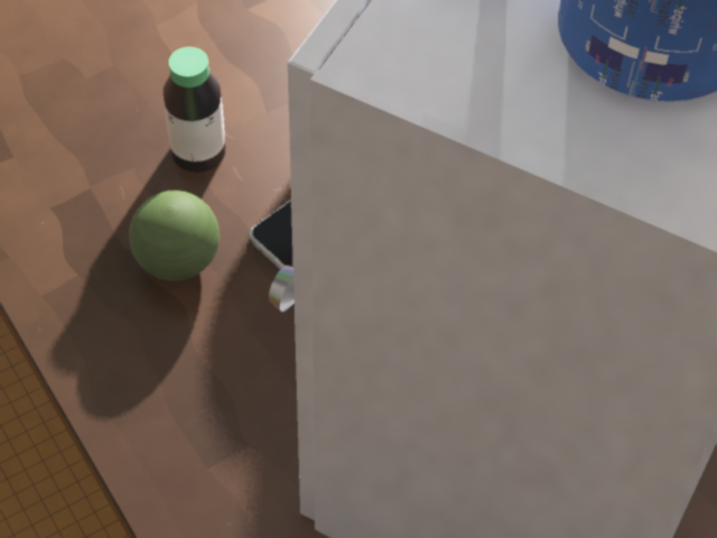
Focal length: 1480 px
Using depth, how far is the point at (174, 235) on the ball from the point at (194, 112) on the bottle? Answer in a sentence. A string stretched from the point at (174, 235) on the ball to the point at (194, 112) on the bottle would measure 11.1 centimeters.
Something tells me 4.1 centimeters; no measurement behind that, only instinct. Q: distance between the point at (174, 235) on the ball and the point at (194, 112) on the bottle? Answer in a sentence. The Euclidean distance from the point at (174, 235) on the ball to the point at (194, 112) on the bottle measures 11.1 centimeters.
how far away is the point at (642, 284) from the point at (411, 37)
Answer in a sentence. Measured in 3D, the distance from the point at (411, 37) to the point at (642, 284) is 15.2 centimeters.
